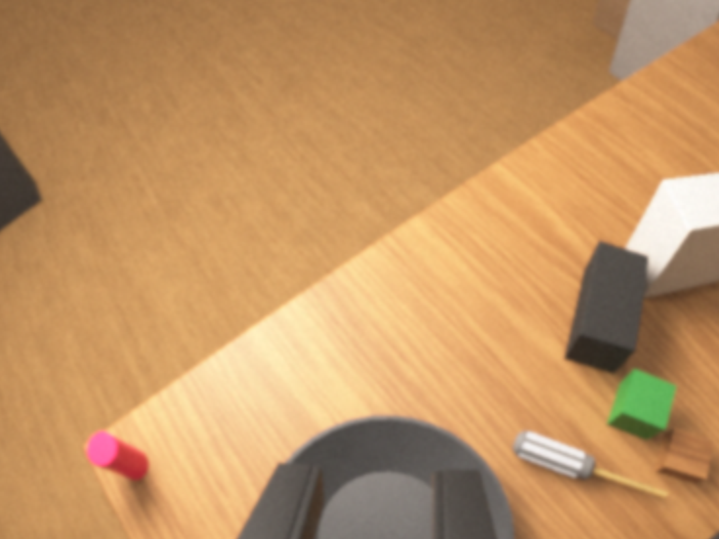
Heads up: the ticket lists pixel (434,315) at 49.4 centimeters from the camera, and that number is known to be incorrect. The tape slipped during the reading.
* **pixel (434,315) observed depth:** 39.4 centimeters
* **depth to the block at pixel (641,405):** 31 centimeters
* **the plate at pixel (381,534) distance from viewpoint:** 31.5 centimeters
